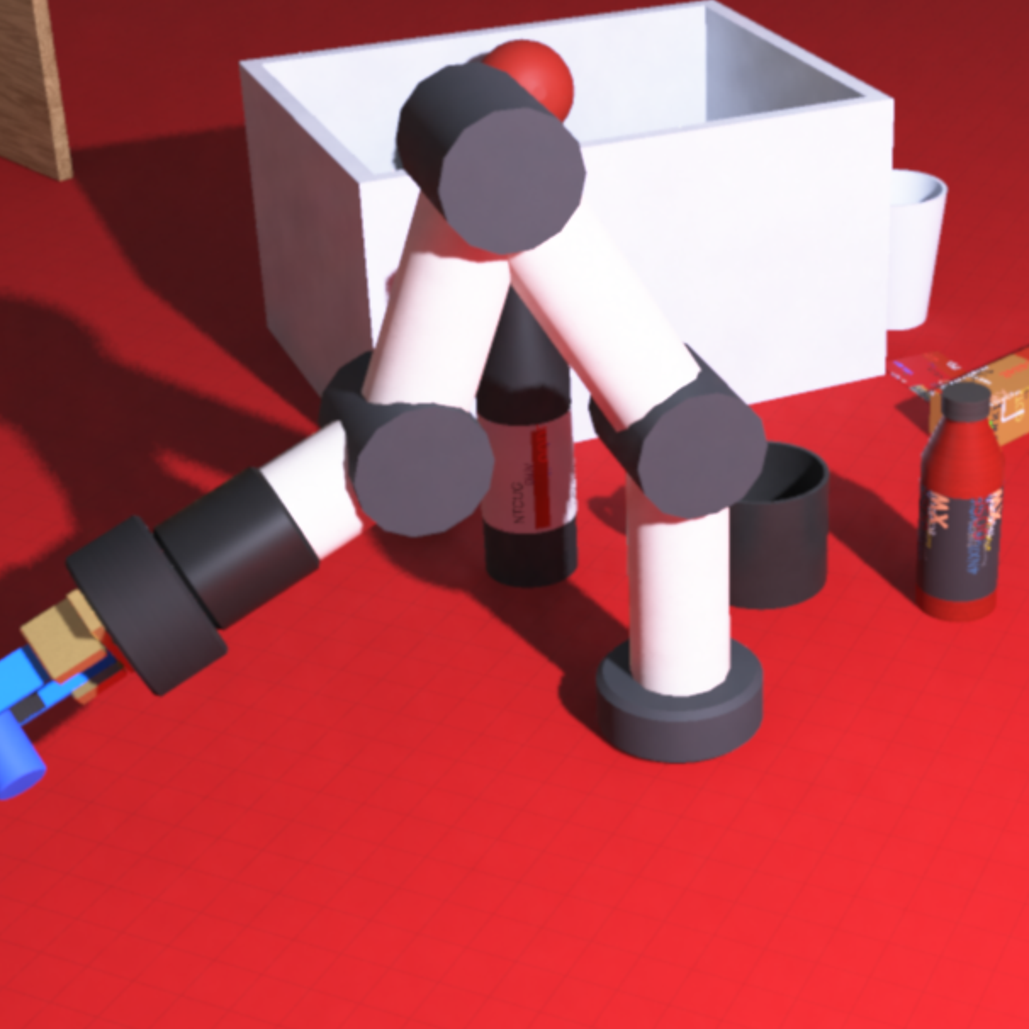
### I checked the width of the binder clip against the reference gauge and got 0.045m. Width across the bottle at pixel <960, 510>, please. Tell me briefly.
The width across the bottle at pixel <960, 510> works out to 0.05m.

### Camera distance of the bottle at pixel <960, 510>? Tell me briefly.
The bottle at pixel <960, 510> has a depth from the camera of 1.29m.

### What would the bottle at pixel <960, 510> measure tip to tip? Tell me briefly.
The span of the bottle at pixel <960, 510> along its longest direction is 0.15m.

